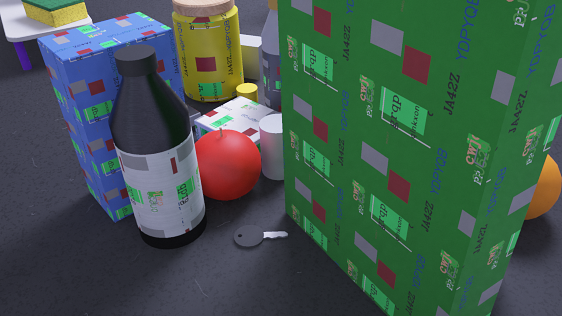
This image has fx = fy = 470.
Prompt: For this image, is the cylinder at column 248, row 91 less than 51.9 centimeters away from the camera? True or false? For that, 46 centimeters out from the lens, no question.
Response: True

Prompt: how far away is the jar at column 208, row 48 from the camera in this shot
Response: Roughly 43.7 centimeters

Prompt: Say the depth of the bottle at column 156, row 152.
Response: Roughly 27 centimeters

